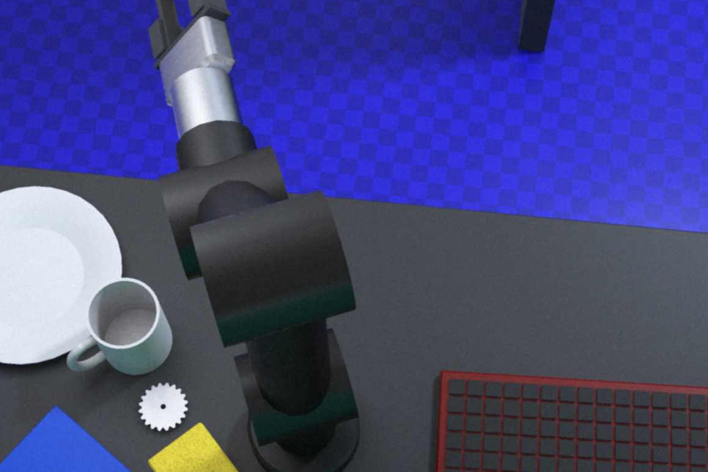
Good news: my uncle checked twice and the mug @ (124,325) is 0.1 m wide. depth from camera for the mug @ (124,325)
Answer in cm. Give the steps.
Actual size: about 10.0 cm (from the question)
Edge pixels: (86, 323), (170, 328)
Size in the image = sqrt((170 - 86)^2 + (328 - 323)^2) = 84 px
Focal length: about 1440 px
Distance from the camera = focal length * actual size / size in the image = 1440 * 10.0 / 84 = 171.4 cm
